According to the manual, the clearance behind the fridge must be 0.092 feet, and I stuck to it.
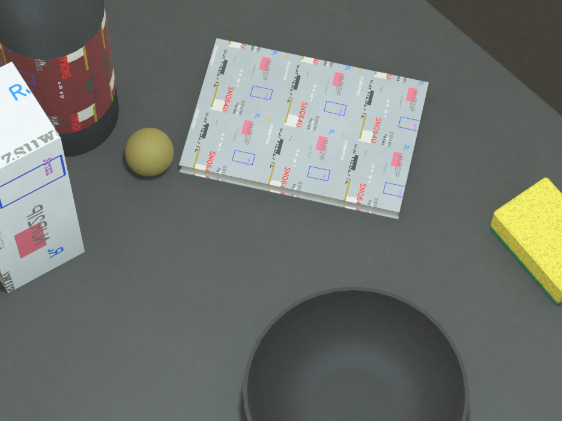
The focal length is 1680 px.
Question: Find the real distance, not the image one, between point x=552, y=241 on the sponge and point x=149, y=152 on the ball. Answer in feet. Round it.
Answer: 1 foot

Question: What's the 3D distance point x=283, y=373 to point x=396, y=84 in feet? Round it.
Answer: 1 foot

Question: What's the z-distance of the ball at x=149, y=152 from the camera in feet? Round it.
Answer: 4 feet

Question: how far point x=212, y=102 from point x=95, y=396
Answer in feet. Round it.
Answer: 1 foot

